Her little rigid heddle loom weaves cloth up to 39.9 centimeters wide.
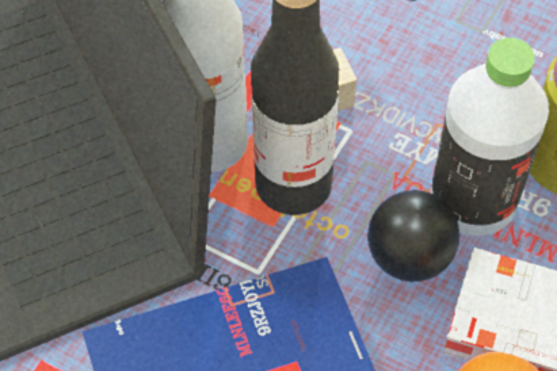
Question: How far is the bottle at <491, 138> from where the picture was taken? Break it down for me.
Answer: Real size ≈ 6.6 cm
Edges: (443, 124), (537, 148)
Size in pixels = √((537 − 443)² + (148 − 124)²) = 97 px
Focal length ≈ 1170 px
Distance = focal length × real size ÷ size in pixels = 1170 × 6.6 ÷ 97 = 79.6 cm
